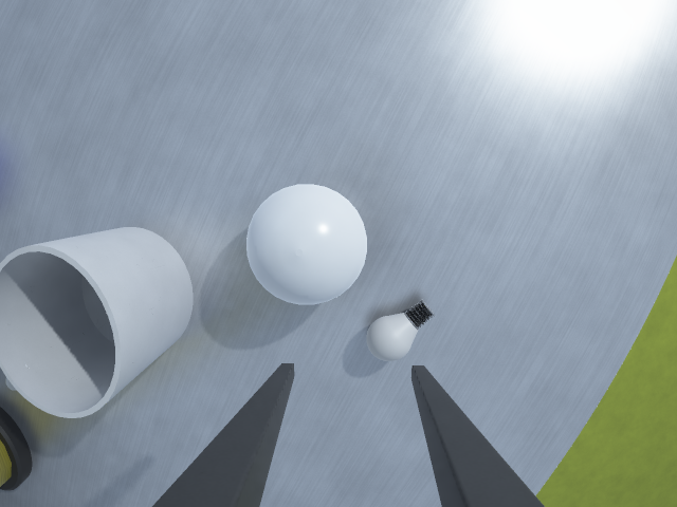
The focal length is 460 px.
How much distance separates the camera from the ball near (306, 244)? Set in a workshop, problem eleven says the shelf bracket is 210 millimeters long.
220 millimeters.
